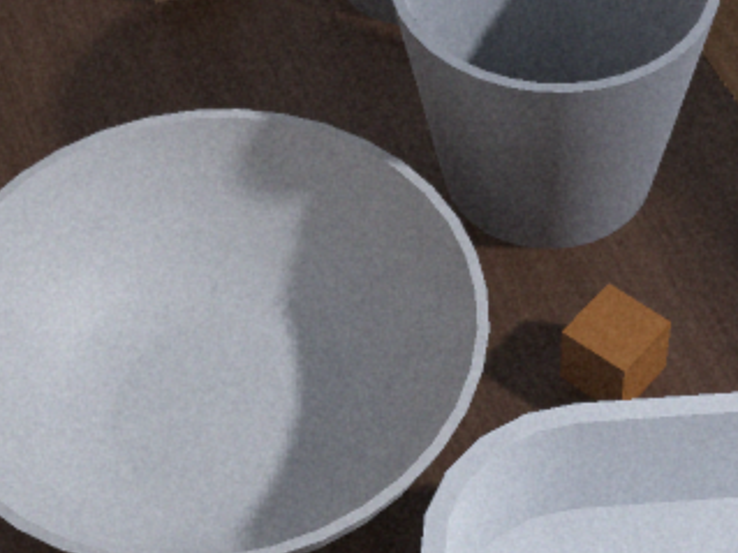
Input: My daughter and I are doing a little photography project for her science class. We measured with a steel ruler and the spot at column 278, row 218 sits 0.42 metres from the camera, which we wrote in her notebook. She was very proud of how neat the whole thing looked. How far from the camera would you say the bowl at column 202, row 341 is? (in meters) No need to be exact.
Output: ~0.42 metres
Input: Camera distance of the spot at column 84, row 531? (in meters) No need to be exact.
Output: ~0.38 metres
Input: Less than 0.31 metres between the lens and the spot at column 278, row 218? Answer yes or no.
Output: no
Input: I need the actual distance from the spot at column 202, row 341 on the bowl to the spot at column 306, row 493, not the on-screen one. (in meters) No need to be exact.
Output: ~0.04 metres
